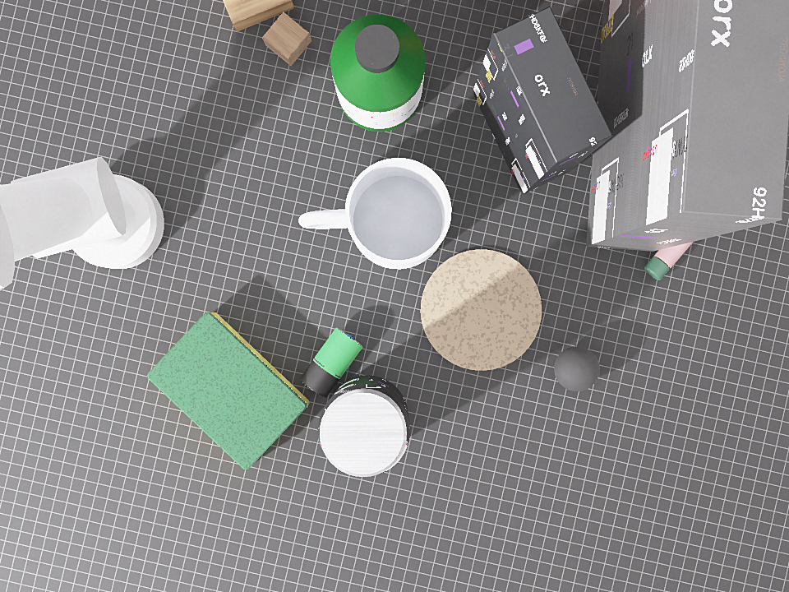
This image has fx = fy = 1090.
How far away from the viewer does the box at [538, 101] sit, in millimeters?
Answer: 686
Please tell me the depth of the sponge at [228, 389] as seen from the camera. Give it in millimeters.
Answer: 835
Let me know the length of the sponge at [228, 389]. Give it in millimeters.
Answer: 106
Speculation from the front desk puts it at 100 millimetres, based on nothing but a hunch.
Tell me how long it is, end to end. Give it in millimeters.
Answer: 106
